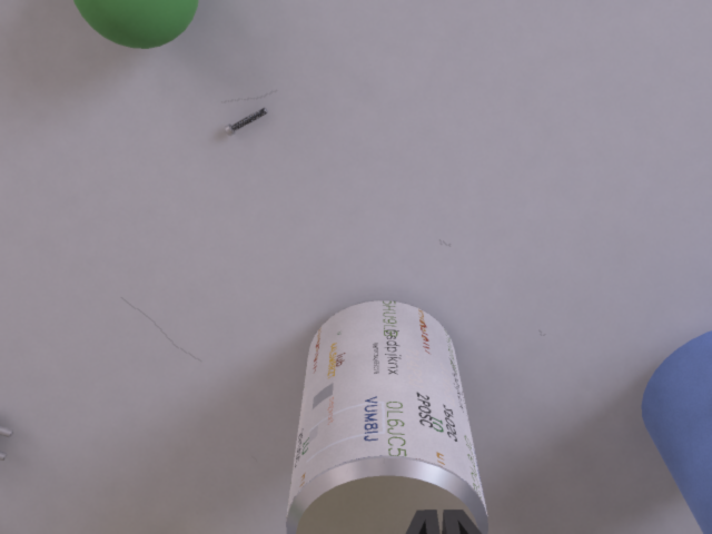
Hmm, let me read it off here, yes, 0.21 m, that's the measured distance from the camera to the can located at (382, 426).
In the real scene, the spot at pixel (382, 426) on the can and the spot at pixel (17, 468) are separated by 0.231 m, point to point.
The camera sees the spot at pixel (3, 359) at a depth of 0.303 m.
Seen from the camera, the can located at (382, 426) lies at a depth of 0.21 m.
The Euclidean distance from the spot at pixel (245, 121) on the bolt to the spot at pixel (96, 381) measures 0.151 m.
